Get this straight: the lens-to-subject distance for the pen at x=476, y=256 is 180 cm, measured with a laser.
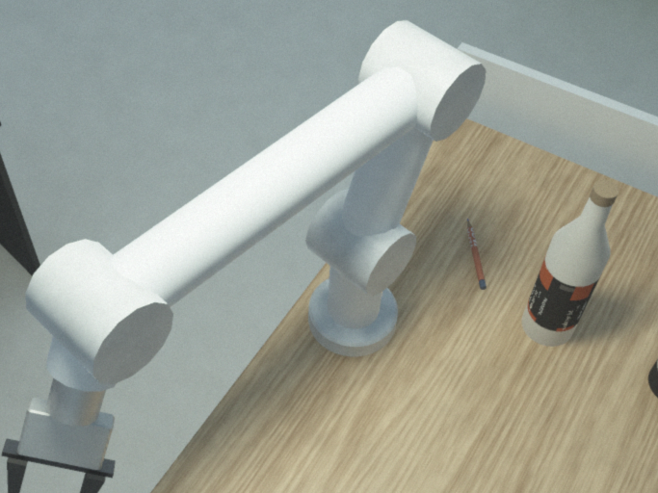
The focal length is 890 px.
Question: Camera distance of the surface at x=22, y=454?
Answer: 116.8 cm.

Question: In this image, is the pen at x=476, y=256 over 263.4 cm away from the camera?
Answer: No.

